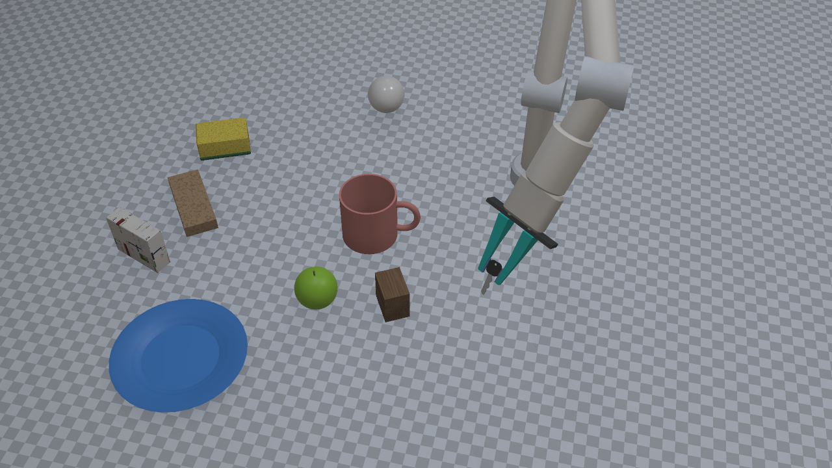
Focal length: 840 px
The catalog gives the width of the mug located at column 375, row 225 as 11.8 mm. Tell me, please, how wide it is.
About 11.8 cm, going by the photo. Is 11.8 mm a typo?
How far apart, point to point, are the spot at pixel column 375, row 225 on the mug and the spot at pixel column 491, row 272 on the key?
approximately 22.1 cm
